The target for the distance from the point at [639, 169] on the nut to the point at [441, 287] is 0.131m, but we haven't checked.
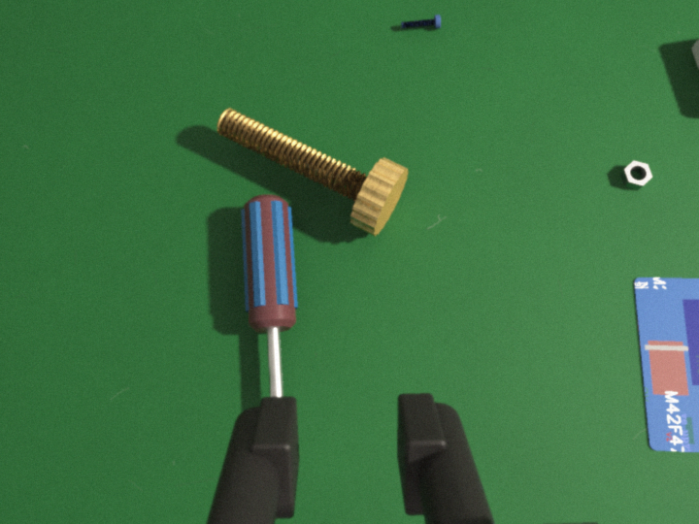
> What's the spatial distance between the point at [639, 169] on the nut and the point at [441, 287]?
0.126m
